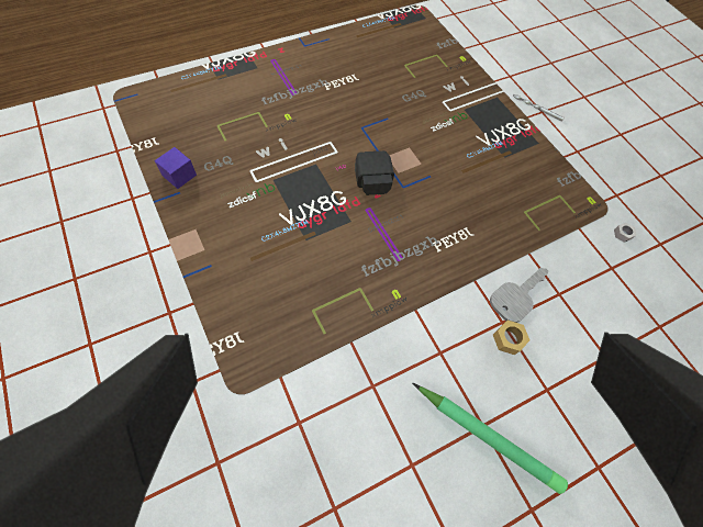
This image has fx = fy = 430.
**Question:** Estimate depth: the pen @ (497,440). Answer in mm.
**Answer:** approximately 261 mm

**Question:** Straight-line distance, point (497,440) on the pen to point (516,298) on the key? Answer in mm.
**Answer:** approximately 102 mm

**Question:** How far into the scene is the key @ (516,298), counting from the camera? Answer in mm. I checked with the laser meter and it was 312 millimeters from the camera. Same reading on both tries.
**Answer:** 312 mm

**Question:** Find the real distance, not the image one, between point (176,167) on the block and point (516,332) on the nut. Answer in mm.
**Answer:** approximately 275 mm

